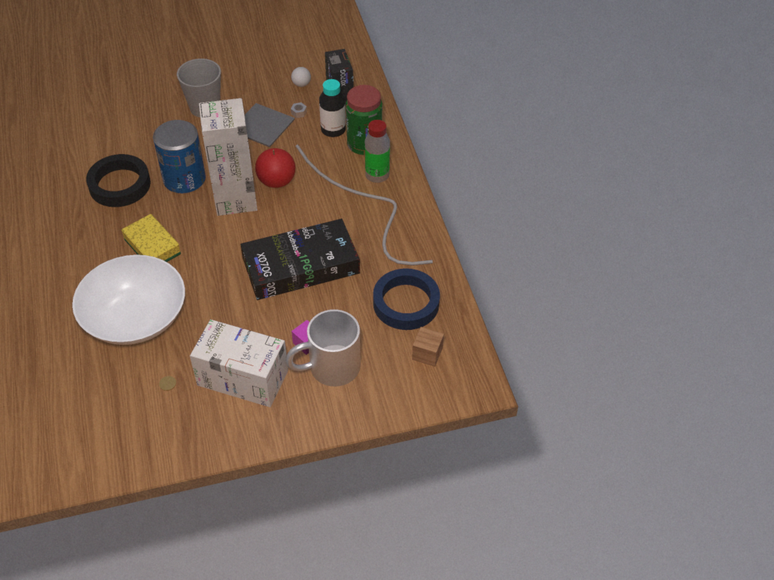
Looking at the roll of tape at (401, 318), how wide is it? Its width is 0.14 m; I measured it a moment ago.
0.14 m

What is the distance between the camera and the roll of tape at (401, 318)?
2.1 m

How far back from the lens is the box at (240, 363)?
1.94 m

